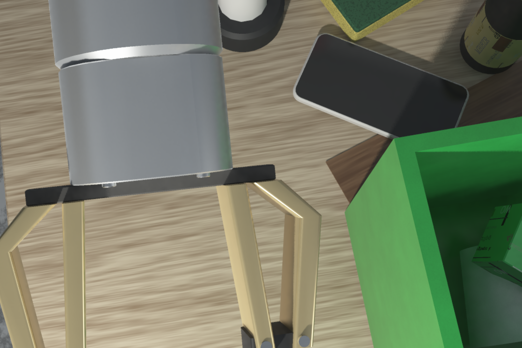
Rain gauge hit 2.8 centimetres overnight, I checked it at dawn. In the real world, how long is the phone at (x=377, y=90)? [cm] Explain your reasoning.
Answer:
Distance ≈ 65.1 cm
Endpoints: (304, 64), (457, 124)
Size in the image = sqrt((457 - 304)^2 + (124 - 64)^2) = 164 px
Focal length ≈ 720 px
Real size = distance * size in the image / focal length = 65.1 * 164 / 720 = 14.8 cm
